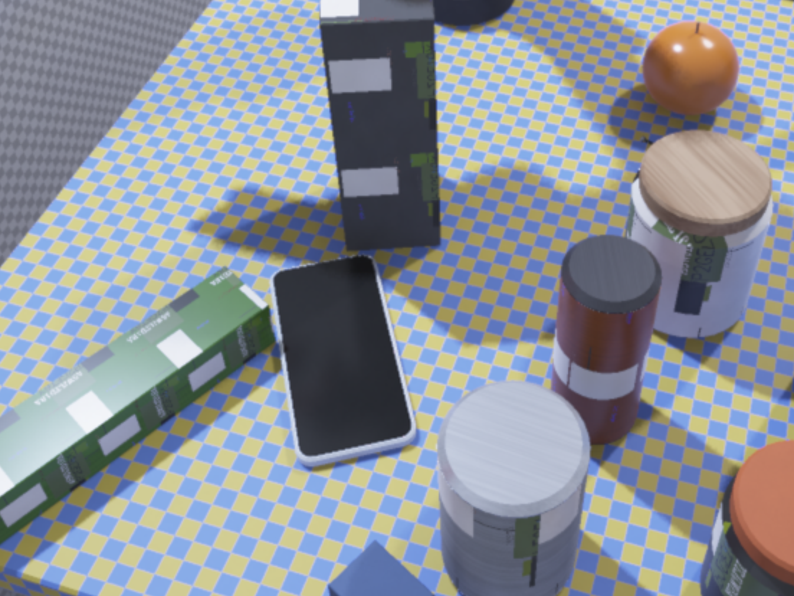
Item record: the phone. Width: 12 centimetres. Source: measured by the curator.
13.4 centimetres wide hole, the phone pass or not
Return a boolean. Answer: true
